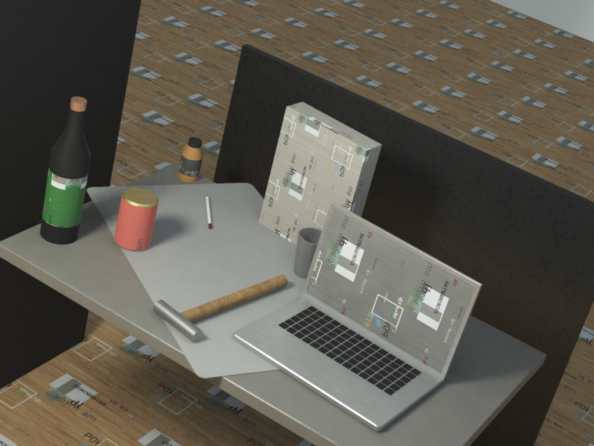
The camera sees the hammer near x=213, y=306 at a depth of 2.27 m.
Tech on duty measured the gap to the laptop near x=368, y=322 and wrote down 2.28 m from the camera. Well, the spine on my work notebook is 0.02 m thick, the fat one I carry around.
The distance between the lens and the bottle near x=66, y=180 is 2.27 m.
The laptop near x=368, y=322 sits 2.28 m from the camera.
